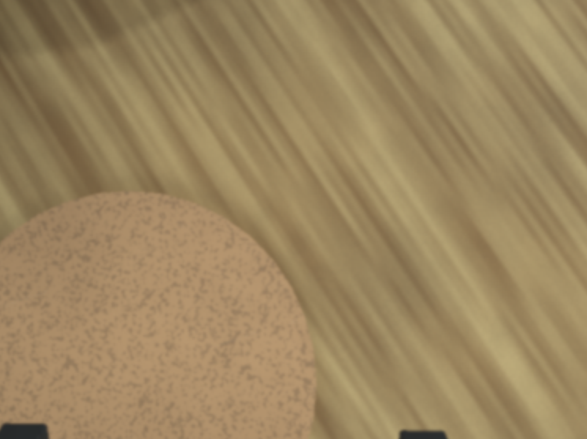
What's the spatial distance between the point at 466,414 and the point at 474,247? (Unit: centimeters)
Close to 4.2cm.
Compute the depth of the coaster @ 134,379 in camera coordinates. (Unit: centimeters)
Looks like 15.8cm.
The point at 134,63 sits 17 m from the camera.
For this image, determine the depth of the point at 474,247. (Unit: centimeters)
Looks like 16.6cm.
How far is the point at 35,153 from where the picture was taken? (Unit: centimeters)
Approximately 16.8cm.
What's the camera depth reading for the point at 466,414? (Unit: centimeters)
16.2cm, roughly.
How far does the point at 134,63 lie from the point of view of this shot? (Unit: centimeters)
That 17 m doesn't fit this picture. I'd estimate 17.1cm.
